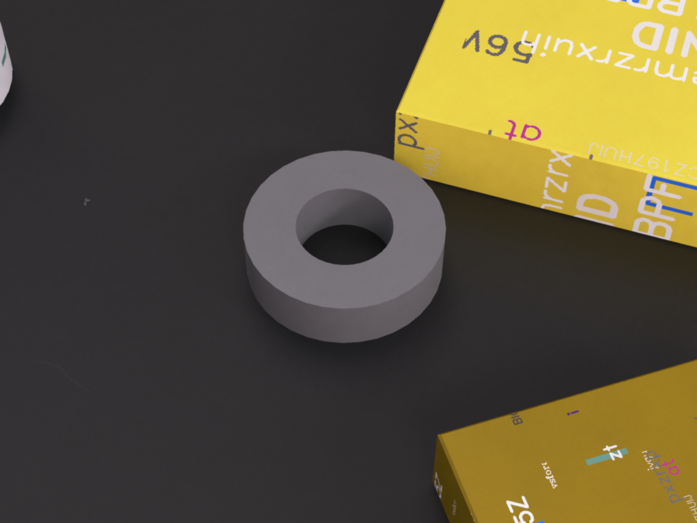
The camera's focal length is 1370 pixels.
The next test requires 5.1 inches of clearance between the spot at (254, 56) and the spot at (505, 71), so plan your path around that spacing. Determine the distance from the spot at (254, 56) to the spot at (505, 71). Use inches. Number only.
4.1

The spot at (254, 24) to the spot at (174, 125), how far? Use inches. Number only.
2.4

